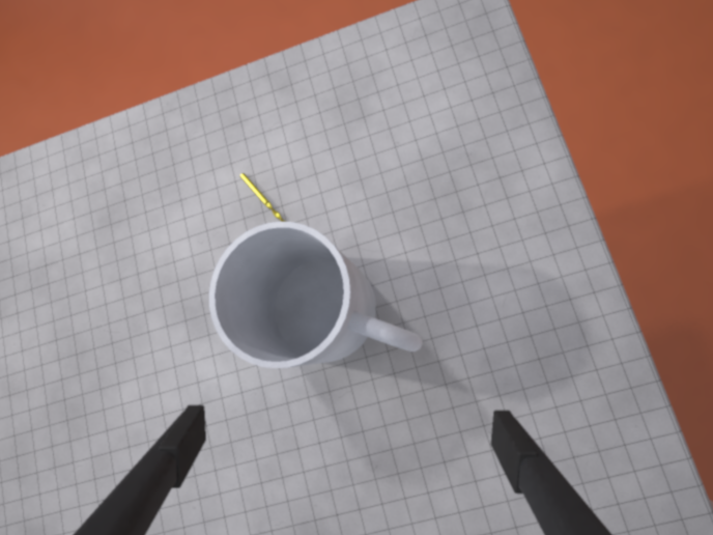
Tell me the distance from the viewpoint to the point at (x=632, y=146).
897mm
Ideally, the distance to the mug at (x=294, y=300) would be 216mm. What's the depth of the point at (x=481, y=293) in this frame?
311mm
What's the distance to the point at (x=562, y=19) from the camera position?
961mm
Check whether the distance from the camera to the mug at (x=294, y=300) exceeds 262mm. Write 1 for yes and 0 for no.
1
